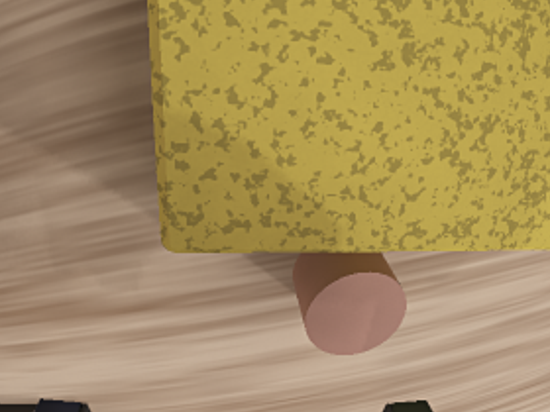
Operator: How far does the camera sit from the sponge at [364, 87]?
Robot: 7.8 cm
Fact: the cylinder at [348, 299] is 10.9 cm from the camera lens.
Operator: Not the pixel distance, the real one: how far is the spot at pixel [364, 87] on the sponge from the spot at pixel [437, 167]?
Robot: 2.3 cm
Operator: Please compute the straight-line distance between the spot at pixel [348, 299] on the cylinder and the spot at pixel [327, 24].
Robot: 6.5 cm
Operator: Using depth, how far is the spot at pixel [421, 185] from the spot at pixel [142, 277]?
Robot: 7.9 cm
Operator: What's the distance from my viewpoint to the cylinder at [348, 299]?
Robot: 10.9 cm
